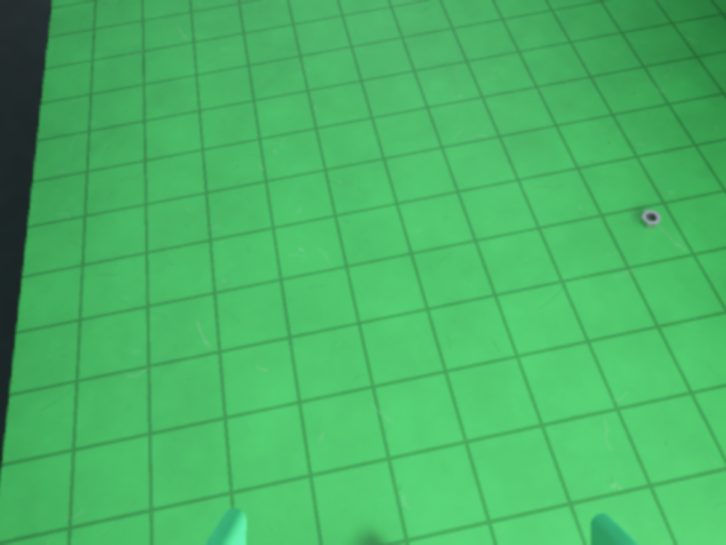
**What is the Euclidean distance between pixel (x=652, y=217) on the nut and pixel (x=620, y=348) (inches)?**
~4.8 inches.

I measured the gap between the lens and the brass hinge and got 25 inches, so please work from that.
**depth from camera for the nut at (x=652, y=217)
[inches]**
~20.8 inches.

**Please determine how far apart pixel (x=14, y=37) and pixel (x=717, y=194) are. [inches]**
~50.9 inches.

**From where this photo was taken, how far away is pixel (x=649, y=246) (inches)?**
~20.4 inches.

